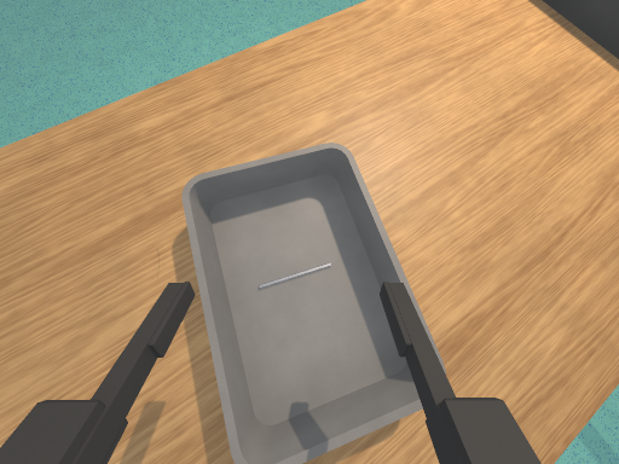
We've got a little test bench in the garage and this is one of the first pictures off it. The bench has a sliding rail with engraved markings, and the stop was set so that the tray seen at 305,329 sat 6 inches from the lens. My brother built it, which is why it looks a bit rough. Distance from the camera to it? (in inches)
6 inches.
